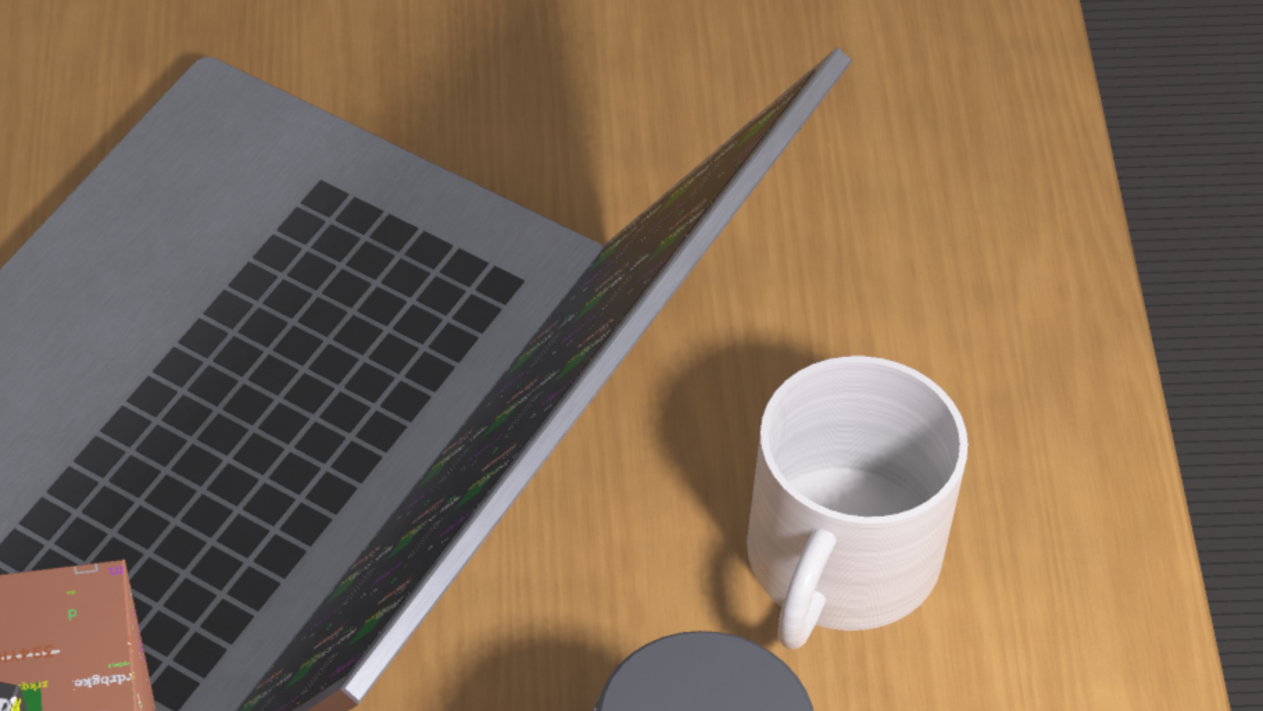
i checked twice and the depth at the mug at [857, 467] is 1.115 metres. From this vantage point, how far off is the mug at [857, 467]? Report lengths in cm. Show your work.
Distance ≈ 111.5 cm (given)
So the depth is 111.5 cm.
